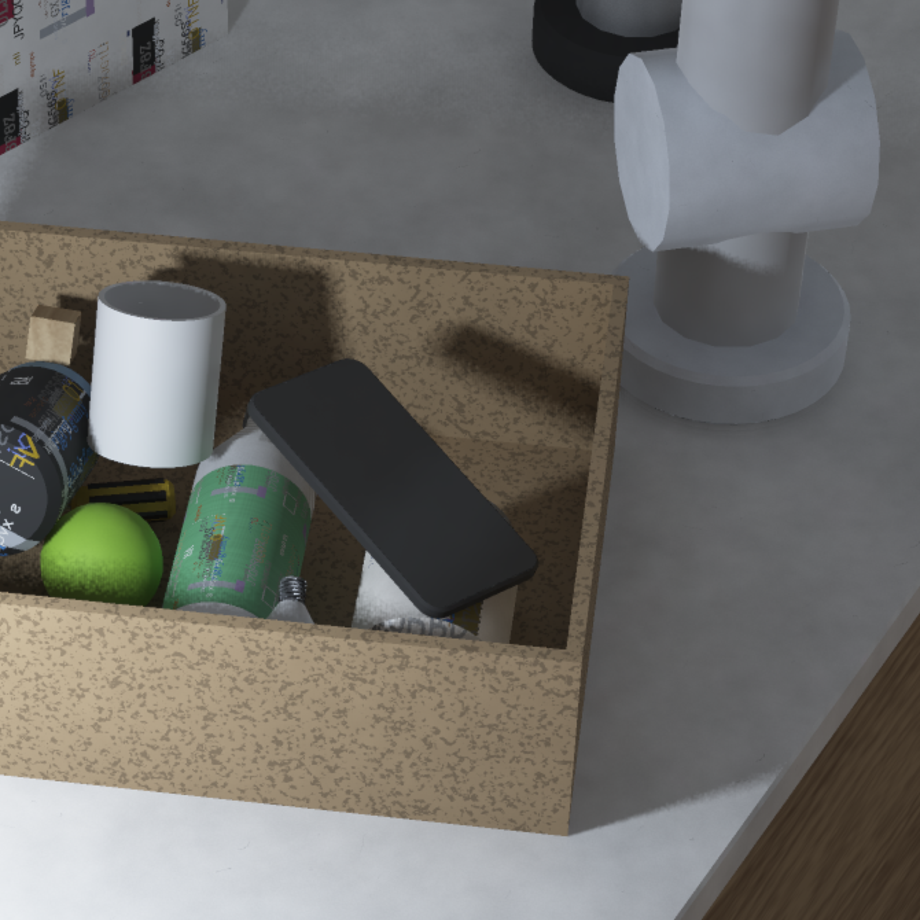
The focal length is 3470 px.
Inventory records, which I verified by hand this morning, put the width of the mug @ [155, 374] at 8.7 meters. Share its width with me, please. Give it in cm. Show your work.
8.7 meters can't be right, so I'll go by the picture.
Depth: about 179.9 cm
Edge pixels: (94, 369), (218, 379)
Size in pixels = sqrt((218 - 94)^2 + (379 - 369)^2) = 124 px
Actual size = depth * size in pixels / focal length = 179.9 * 124 / 3470 = 6.4 cm
